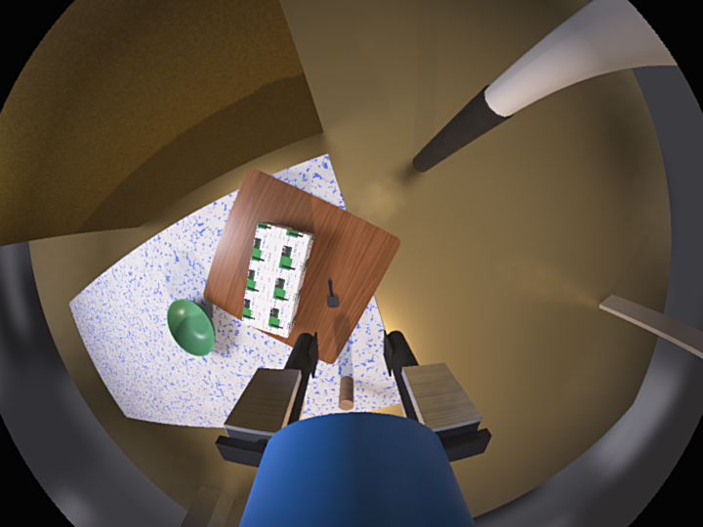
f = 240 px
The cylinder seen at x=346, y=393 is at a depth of 0.431 metres.
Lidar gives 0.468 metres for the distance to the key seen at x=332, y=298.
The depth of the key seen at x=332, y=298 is 0.468 metres.
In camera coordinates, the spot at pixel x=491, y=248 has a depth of 1.108 metres.
